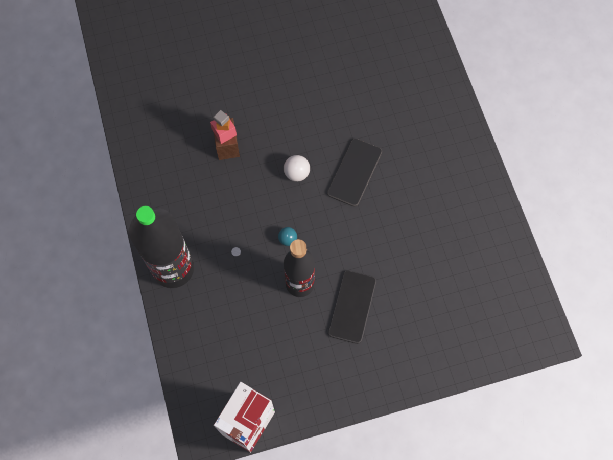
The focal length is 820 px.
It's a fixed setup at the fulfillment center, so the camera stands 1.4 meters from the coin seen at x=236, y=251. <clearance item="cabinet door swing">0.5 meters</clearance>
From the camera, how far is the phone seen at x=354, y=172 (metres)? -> 1.44 meters
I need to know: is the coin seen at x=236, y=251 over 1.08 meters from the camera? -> Yes
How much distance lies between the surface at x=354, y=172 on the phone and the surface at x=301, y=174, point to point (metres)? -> 0.1 meters
